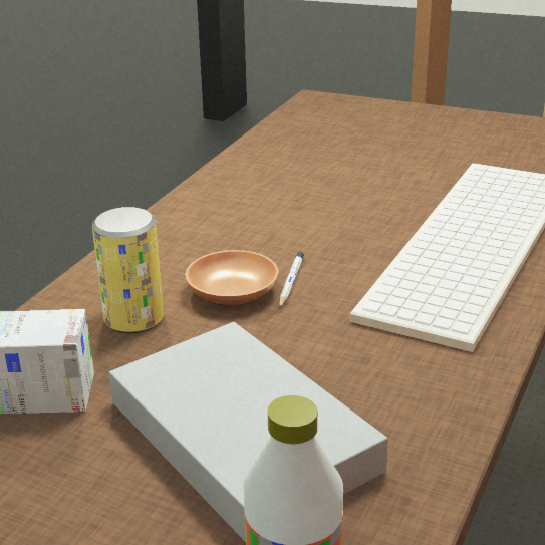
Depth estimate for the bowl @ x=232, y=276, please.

1084 mm

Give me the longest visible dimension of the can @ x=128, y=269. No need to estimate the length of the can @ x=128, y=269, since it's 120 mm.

120 mm

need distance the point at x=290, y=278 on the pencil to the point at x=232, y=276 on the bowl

62 mm

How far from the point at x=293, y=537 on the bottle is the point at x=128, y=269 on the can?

402 mm

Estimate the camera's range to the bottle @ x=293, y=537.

515 mm

